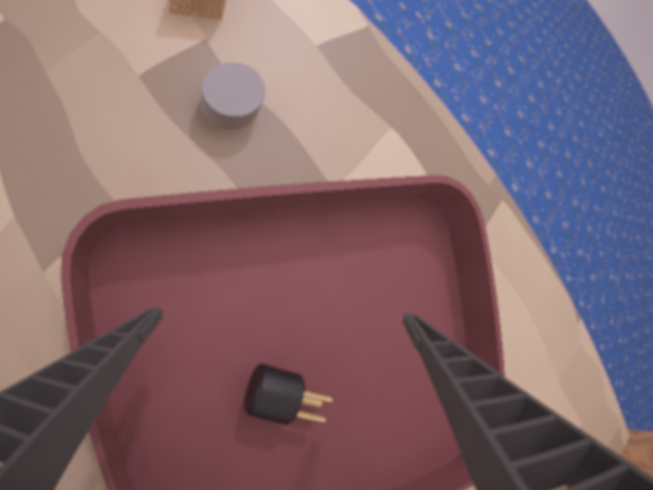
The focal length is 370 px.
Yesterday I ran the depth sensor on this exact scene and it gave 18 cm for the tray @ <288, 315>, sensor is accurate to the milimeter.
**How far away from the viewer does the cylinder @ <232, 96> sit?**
Roughly 16.8 cm.

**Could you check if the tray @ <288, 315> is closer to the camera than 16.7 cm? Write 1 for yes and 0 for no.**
0

